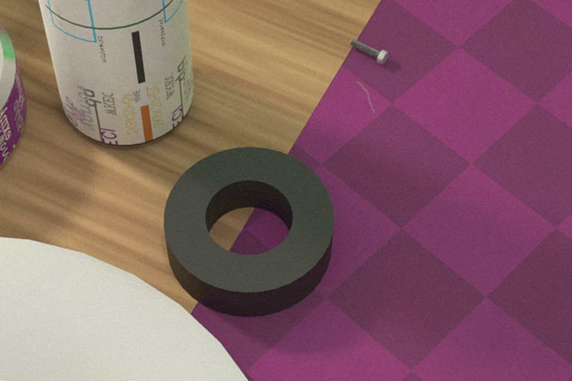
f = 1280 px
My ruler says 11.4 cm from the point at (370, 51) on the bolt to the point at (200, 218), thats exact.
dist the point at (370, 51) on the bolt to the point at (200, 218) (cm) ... 11.4
